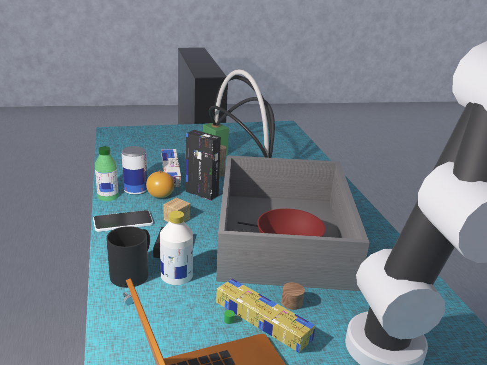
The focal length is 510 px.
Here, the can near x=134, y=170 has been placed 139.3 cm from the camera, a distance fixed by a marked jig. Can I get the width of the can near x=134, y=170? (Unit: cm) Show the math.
Distance from the camera = 139.3 cm, as given
Endpoints: (122, 171), (146, 170)
Size in the image = √((146 - 122)² + (171 - 170)²) = 24 px
Physical size = distance from the camera × size in the image / focal length = 139.3 × 24 / 510 = 6.6 cm
